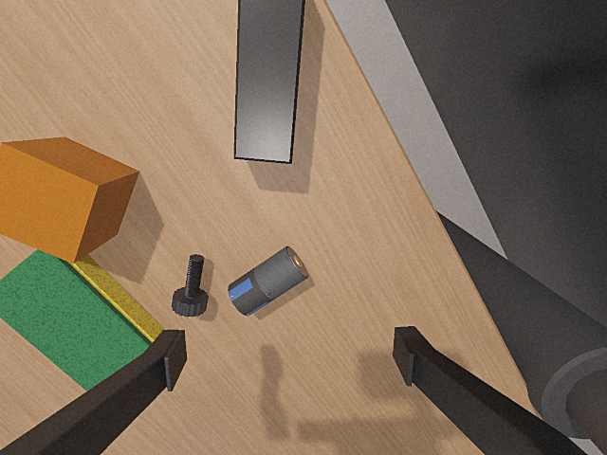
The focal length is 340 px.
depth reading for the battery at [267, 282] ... 224 mm
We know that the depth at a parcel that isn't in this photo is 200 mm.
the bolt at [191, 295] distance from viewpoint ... 237 mm
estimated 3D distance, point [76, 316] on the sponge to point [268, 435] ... 185 mm
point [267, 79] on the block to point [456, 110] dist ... 954 mm
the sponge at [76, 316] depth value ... 229 mm
